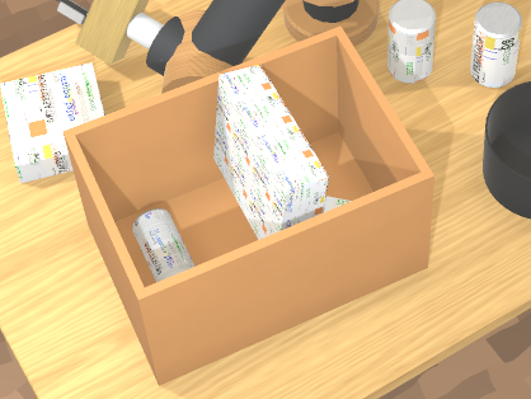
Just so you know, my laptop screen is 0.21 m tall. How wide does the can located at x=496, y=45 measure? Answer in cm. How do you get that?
Distance ≈ 208.1 cm
Opposite edges: (472, 42), (518, 47)
Span in the image = √((518 - 472)² + (47 - 42)²) = 46 px
Focal length ≈ 1480 px
Actual span = distance × span in the image / focal length = 208.1 × 46 / 1480 = 6.5 cm
